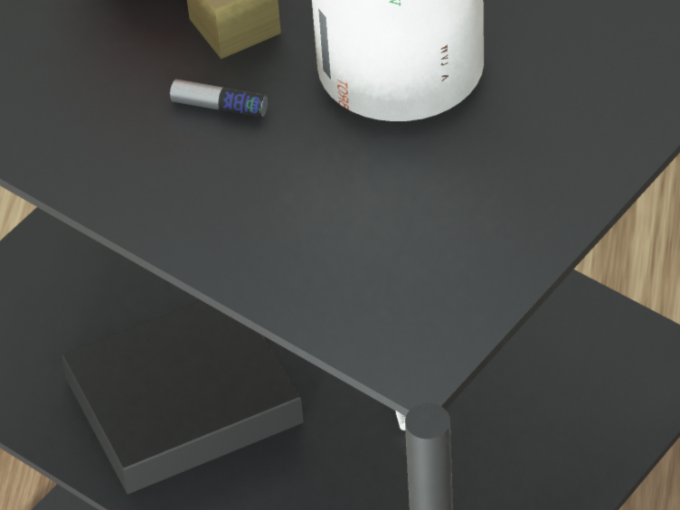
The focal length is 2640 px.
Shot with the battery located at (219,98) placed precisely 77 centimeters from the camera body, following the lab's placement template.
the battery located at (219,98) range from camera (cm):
77
